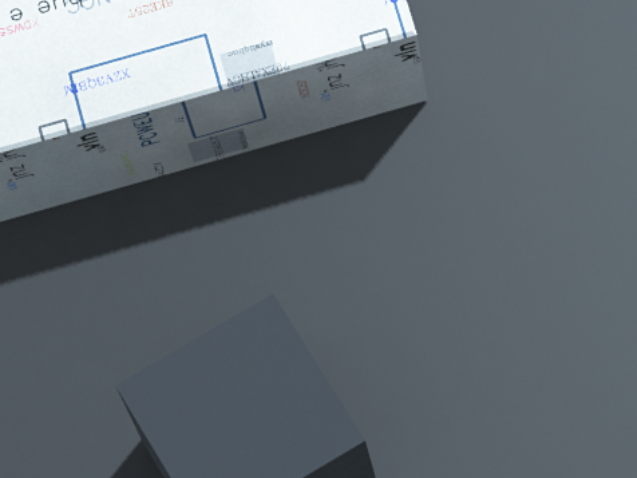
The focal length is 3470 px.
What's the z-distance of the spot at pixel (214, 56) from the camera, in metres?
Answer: 0.72 m
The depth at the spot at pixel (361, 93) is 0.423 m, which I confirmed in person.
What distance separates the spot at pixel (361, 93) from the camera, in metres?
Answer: 0.423 m
